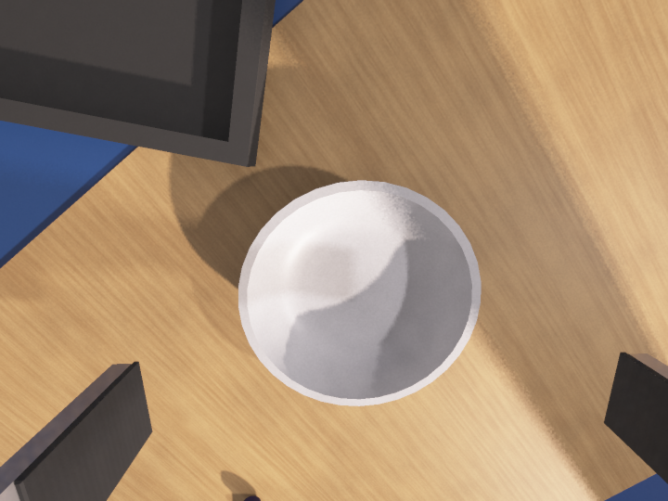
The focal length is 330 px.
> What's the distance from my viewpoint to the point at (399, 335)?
130 millimetres
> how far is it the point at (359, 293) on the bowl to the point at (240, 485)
113 millimetres
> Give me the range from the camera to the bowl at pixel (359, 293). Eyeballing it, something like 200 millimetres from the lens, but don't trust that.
127 millimetres
